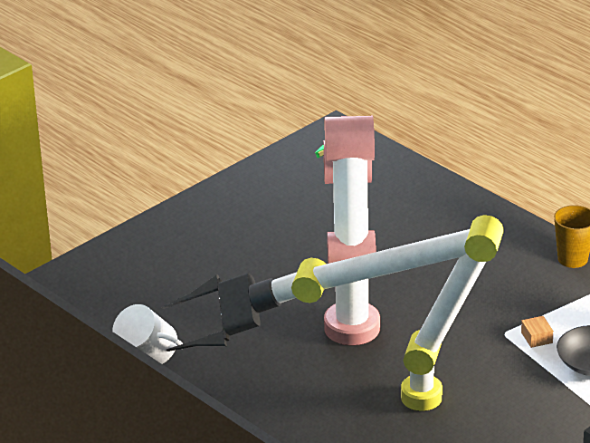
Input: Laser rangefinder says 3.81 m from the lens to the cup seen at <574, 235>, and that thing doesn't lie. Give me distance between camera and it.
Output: 3.81 m.
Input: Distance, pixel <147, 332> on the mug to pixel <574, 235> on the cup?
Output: Around 0.75 m.
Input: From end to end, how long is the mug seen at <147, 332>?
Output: Around 0.1 m.
